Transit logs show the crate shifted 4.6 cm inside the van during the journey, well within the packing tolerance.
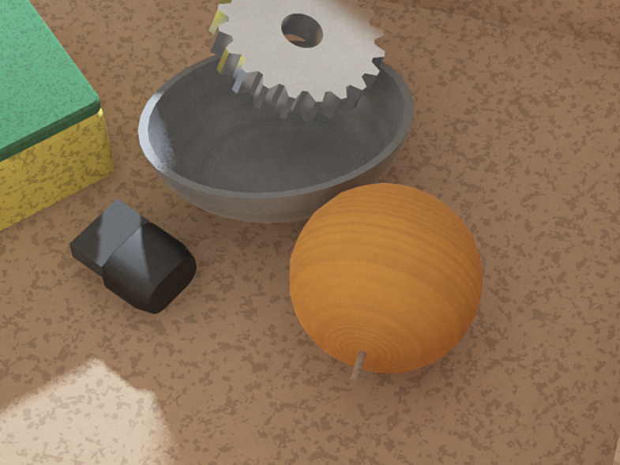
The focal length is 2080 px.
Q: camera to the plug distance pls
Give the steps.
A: True size ≈ 3.7 cm
Edge pixels: (95, 219), (177, 296)
Size in the image = √((177 − 95)² + (296 − 219)²) = 112 px
Distance from the camera = focal length × true size ÷ size in the image = 2080 × 3.7 ÷ 112 = 68.7 cm
